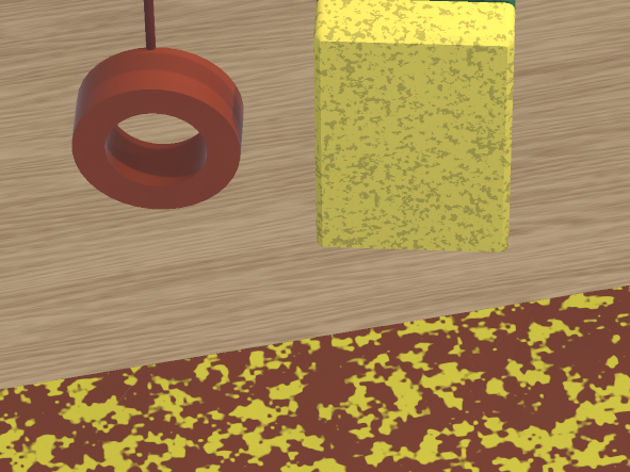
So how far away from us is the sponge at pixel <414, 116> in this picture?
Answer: Around 1.32 m.
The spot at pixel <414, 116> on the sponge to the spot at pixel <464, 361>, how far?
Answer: The distance is about 0.46 m.
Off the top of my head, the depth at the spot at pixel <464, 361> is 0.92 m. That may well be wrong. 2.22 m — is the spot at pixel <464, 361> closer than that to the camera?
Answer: Yes
